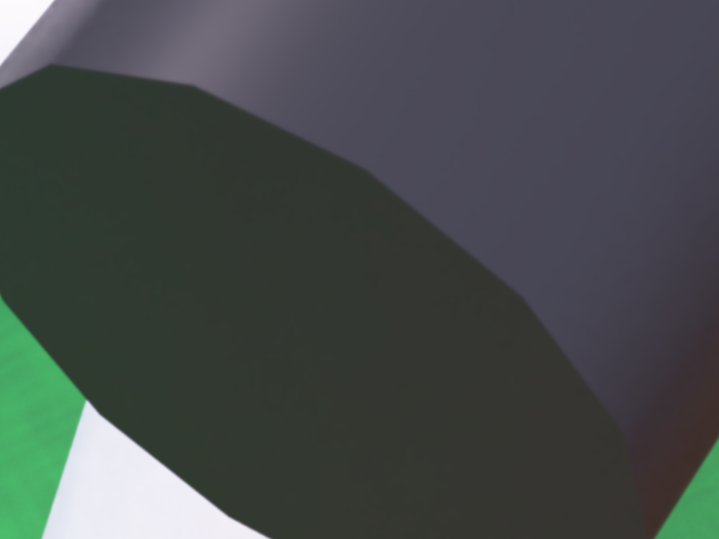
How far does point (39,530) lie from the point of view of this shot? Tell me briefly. 103.8 centimetres or so.
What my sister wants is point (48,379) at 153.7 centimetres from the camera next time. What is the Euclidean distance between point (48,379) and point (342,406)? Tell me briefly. It's about 64.3 centimetres.
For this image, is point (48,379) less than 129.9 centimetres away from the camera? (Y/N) Y
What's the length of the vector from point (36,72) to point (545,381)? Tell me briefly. About 7.3 centimetres, straight-line.
